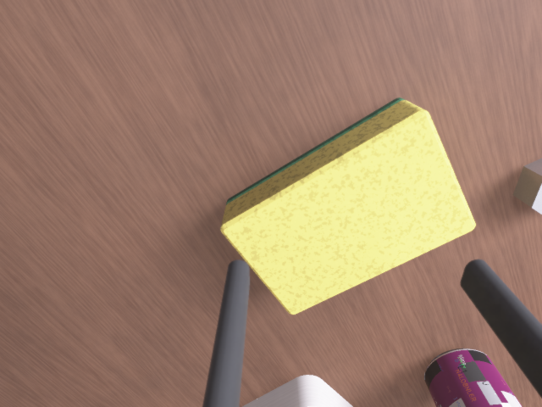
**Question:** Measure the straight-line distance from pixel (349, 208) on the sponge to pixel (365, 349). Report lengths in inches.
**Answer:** I'd say 6 inches.

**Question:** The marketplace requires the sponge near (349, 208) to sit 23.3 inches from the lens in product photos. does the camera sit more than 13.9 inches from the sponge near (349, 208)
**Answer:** No.

